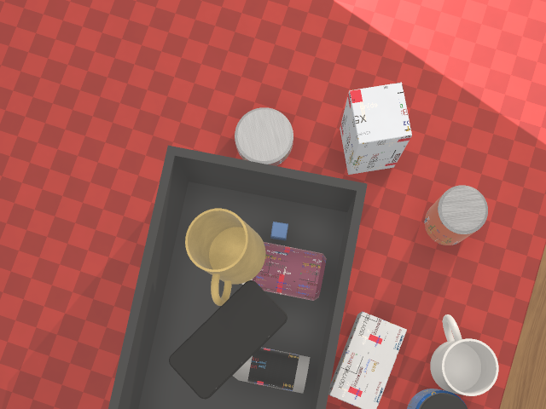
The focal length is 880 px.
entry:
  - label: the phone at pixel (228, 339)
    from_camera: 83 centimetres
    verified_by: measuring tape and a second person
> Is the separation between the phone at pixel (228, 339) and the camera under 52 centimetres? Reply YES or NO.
NO
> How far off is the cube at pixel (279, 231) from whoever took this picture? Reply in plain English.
It's 92 centimetres away.
